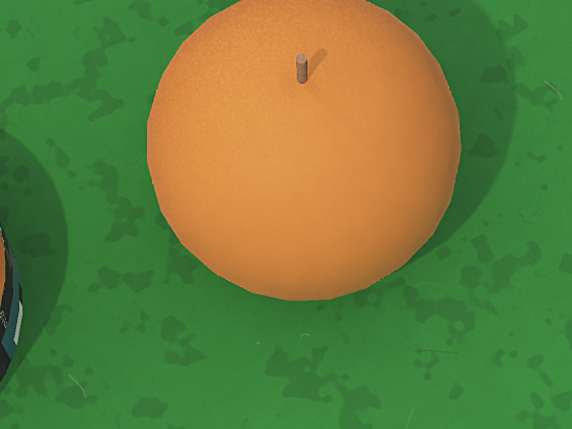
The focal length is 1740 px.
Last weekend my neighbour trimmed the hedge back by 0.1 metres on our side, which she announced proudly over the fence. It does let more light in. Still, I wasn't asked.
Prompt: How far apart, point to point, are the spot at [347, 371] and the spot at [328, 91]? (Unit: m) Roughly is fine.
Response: 0.08

